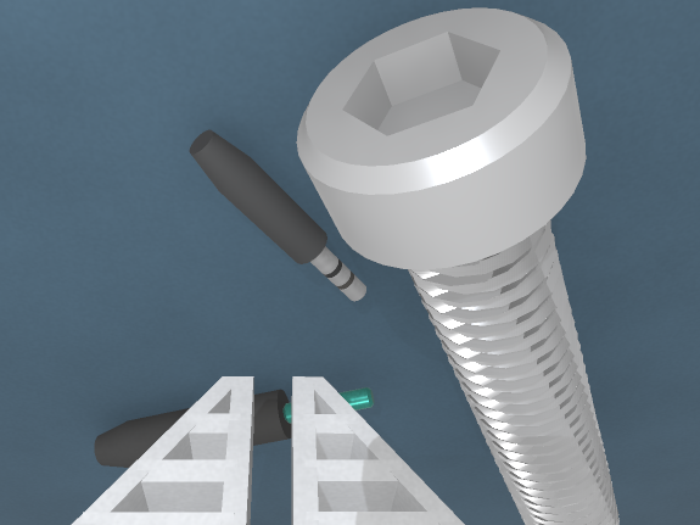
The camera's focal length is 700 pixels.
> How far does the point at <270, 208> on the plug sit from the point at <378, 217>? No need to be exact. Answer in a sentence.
A string stretched from the point at <270, 208> on the plug to the point at <378, 217> would measure 3 cm.
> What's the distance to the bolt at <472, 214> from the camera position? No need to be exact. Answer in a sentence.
The distance between the lens and the bolt at <472, 214> is 7 cm.
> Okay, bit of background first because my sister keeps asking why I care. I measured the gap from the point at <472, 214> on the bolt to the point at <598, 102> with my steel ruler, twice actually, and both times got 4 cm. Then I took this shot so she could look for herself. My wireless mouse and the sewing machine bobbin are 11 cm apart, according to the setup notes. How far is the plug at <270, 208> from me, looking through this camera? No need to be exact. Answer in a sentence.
In camera coordinates, the plug at <270, 208> has a depth of 10 cm.
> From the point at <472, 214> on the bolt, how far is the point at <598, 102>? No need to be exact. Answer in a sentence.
The direct distance between the point at <472, 214> on the bolt and the point at <598, 102> works out to 4 cm.
